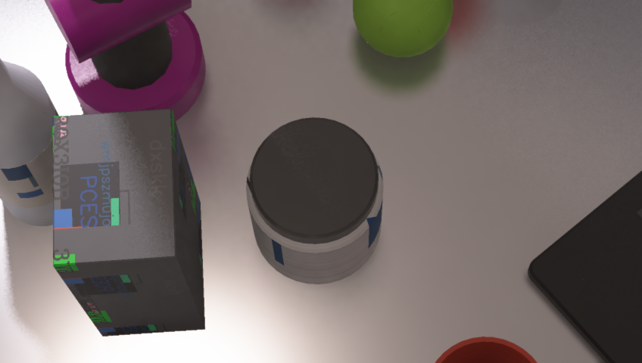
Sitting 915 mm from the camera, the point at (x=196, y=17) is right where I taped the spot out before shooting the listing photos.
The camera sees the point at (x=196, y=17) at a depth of 915 mm.
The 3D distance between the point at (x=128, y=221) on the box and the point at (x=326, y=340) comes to 180 mm.
